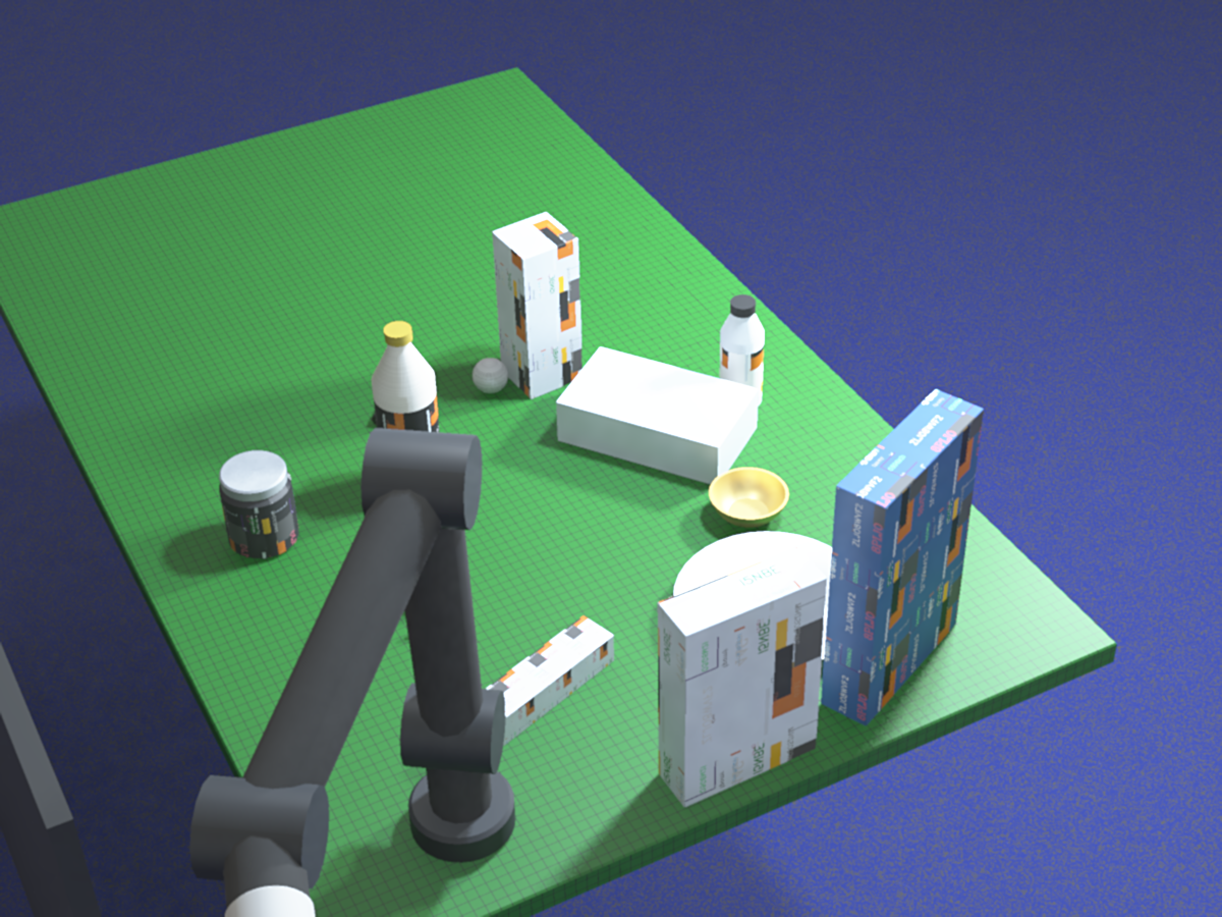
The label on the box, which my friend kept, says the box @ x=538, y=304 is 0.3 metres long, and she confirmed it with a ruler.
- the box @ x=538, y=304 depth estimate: 3.2 metres
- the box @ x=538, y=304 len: 0.3 metres
